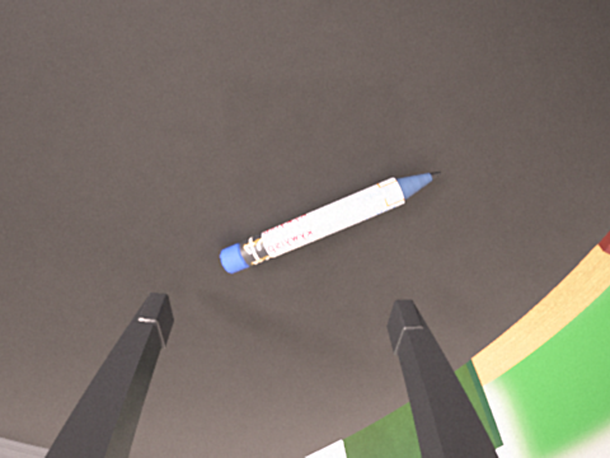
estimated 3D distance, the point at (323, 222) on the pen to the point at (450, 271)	4 inches.
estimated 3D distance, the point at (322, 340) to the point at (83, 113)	7.4 inches.
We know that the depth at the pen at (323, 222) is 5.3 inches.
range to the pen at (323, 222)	5.3 inches.
